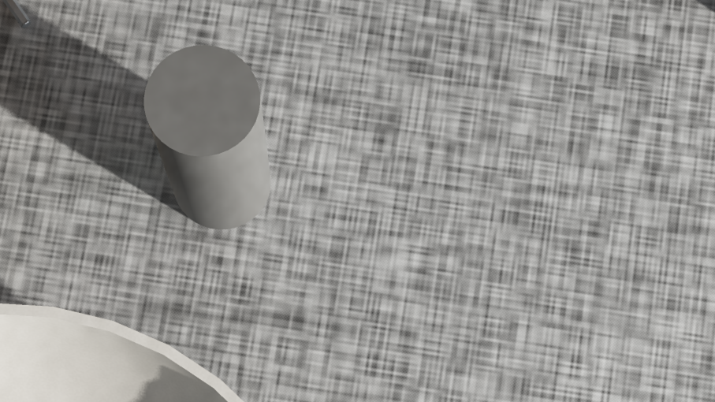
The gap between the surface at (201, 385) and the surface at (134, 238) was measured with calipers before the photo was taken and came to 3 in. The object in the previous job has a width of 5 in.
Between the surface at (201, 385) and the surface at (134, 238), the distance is 3 in.
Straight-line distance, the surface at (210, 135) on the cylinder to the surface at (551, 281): 5 in.
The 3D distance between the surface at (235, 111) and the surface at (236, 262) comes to 4 in.
